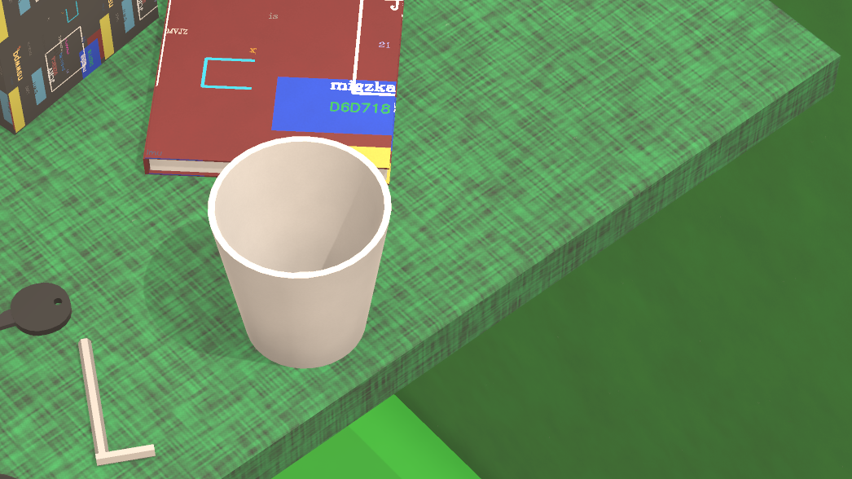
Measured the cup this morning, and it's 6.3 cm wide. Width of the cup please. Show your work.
Physical span: about 6.3 cm, as given
So the width is 6.3 cm.
